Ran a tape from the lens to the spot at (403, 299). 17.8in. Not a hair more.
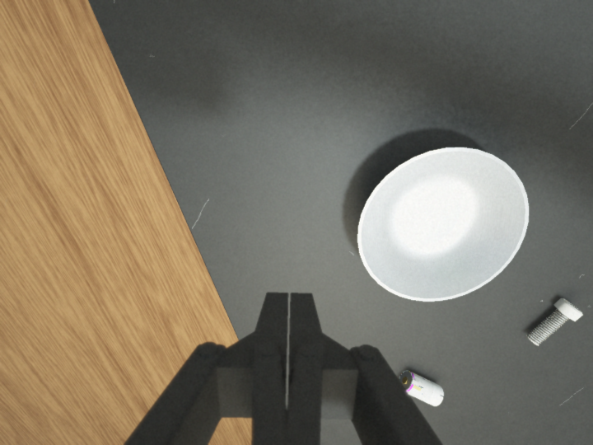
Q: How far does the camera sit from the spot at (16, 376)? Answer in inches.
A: The camera is 60.6in from the spot at (16, 376).
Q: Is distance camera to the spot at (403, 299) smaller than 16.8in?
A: no
